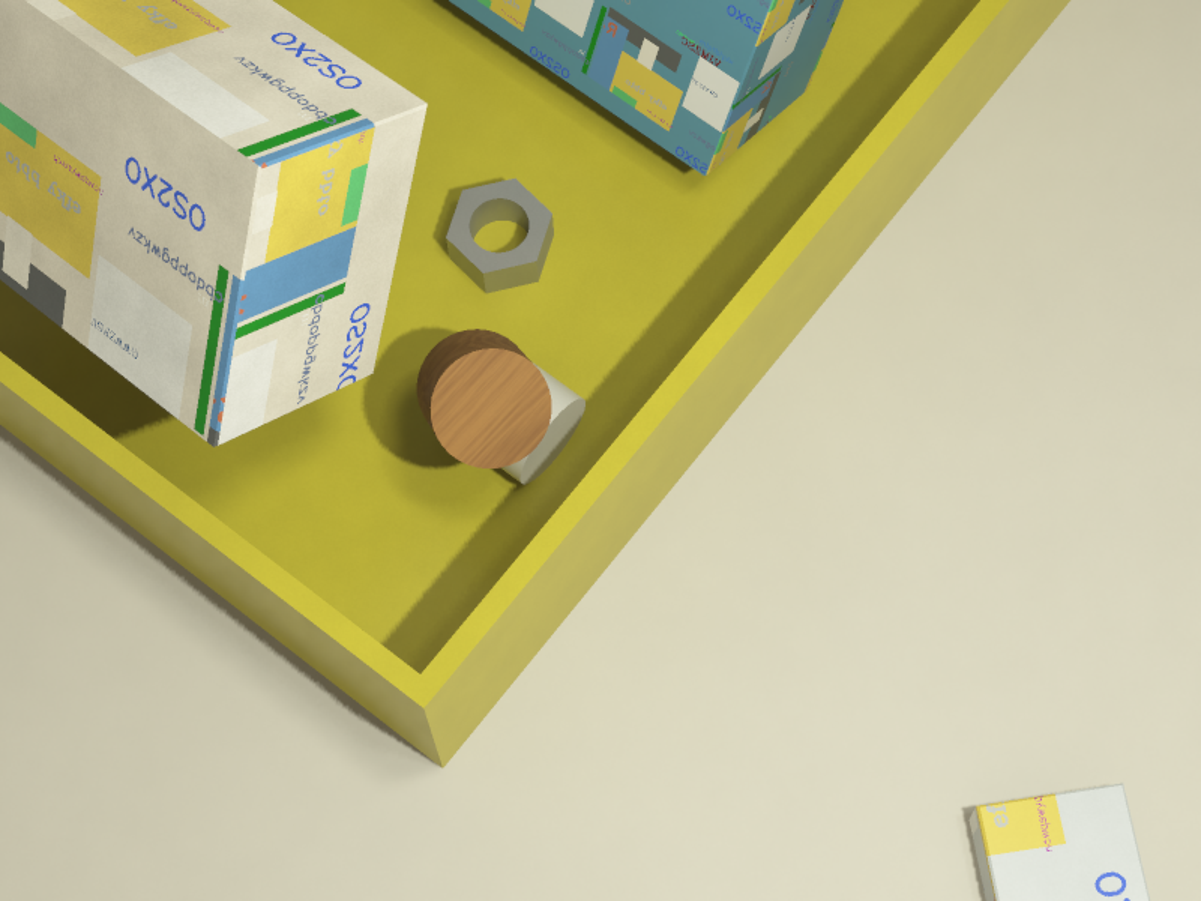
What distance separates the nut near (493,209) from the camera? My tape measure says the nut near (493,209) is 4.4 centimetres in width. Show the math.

Physical size ≈ 4.4 cm, as given
Edge pixels: (447, 247), (552, 224)
Apparent size = √((552 − 447)² + (247 − 224)²) = 107 px
Focal length ≈ 2530 px
Depth = focal length × physical size / apparent size = 2530 × 4.4 / 107 = 104.0 cm
